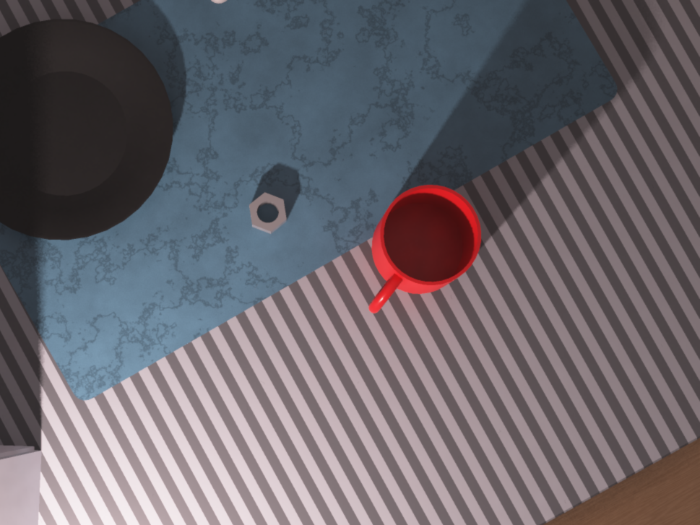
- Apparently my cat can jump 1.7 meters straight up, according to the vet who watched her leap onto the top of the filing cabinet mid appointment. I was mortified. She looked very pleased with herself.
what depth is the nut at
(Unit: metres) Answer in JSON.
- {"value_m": 1.23}
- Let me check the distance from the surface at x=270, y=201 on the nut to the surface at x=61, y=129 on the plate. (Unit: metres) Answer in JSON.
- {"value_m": 0.21}
